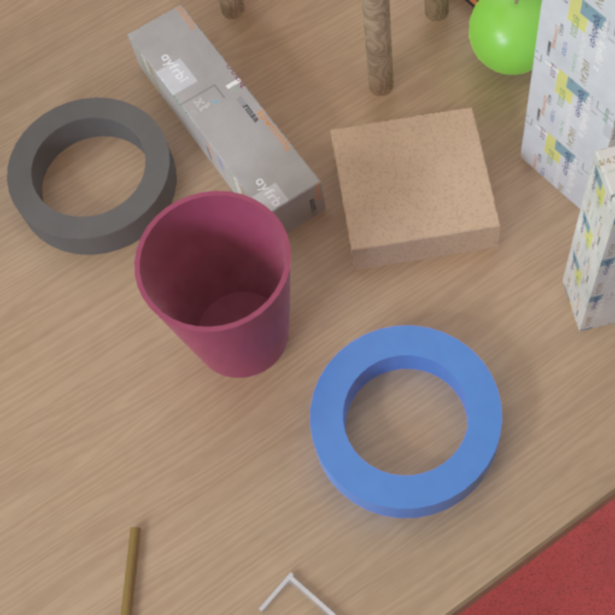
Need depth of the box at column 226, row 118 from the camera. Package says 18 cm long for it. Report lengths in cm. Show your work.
True size ≈ 18.0 cm (from the question)
Edge pixels: (148, 23), (304, 221)
Apparent size = √((304 - 148)² + (221 - 23)²) = 252 px
Focal length ≈ 1150 px
Distance from the camera = focal length · true size / apparent size = 1150 · 18.0 / 252 = 82.1 cm
